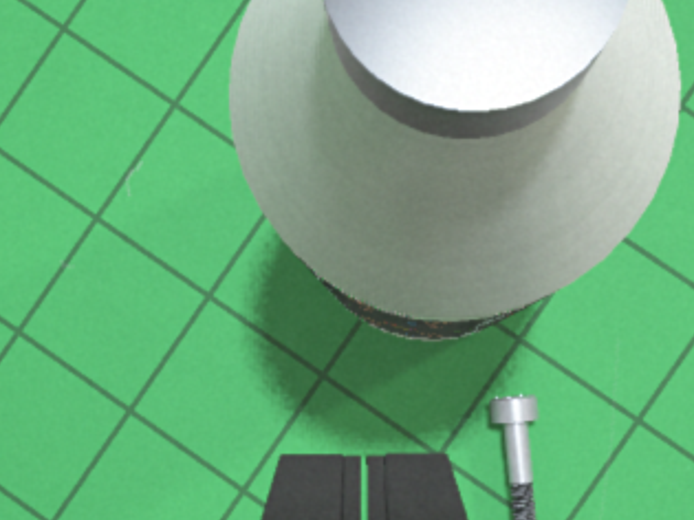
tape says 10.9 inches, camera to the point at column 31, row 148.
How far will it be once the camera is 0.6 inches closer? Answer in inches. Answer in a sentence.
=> That comes to 10.3 inches.
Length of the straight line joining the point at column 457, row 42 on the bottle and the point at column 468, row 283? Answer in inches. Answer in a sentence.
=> I get 1.9 inches.
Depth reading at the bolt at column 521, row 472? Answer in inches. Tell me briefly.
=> Depth: 10 inches.
